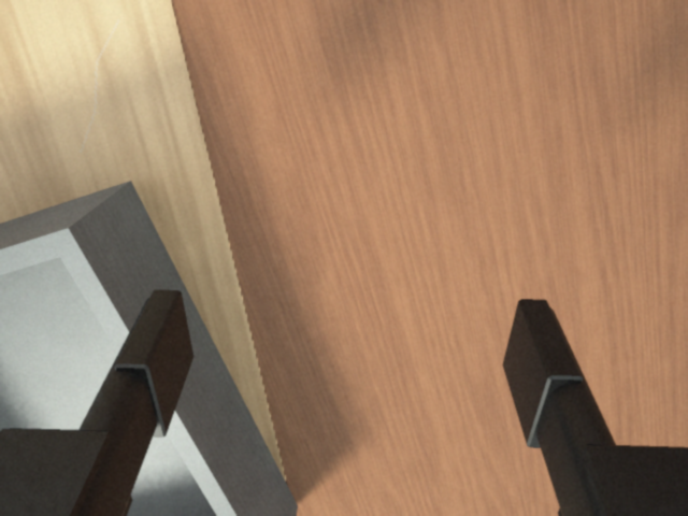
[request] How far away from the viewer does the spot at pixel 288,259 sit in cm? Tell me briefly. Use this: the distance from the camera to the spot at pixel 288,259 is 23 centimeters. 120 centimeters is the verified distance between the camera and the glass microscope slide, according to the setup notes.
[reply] The camera is separated from the spot at pixel 288,259 by 23 centimeters.
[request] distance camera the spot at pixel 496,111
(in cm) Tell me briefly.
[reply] The z-distance from the camera to the spot at pixel 496,111 is 19.9 centimeters.
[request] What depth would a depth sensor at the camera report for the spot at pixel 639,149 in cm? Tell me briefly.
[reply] Seen from the camera, the spot at pixel 639,149 lies at a depth of 20.2 centimeters.
